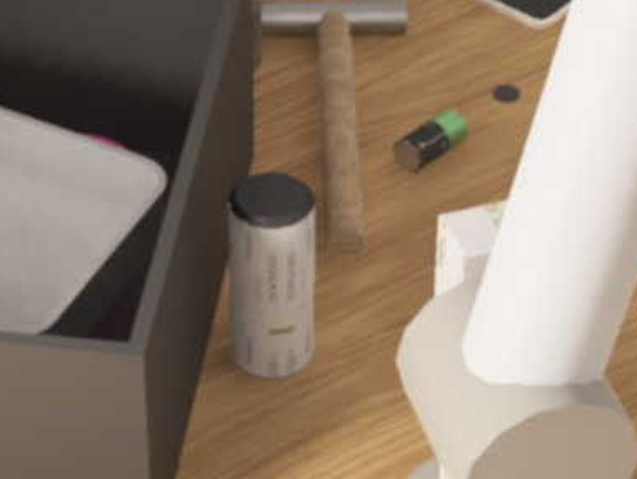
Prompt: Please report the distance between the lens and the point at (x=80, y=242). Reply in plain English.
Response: About 1.58 meters from the camera.

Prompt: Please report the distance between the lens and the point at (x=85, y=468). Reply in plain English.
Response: That's 1.45 meters.

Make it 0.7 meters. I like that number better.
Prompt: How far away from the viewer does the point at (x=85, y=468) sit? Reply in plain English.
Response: Maybe 1.45 meters.

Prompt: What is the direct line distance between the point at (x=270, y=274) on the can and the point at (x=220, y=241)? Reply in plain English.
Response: I'd say 0.11 meters.

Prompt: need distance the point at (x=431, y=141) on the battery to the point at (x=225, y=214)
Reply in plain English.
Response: Somewhere around 0.18 meters.

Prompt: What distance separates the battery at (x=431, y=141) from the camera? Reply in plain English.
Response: The depth is 1.78 meters.

